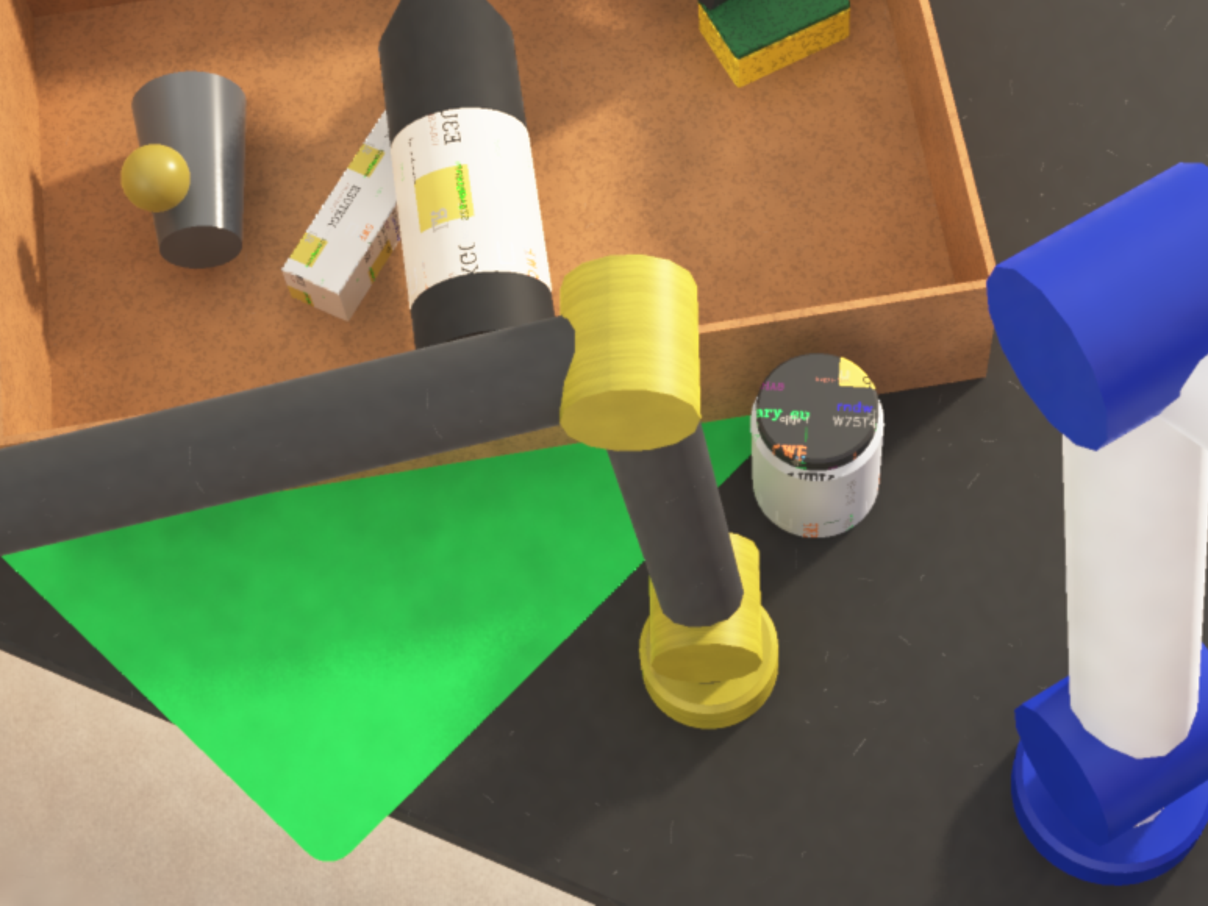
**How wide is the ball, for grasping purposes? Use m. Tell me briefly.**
About 0.04 meters across.

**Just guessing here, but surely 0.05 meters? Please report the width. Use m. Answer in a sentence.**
I'd estimate 0.04 meters.

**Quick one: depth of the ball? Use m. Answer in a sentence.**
I'd say 1.5 meters.

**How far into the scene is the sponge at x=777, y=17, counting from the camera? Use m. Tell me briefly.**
Maybe 1.61 meters.

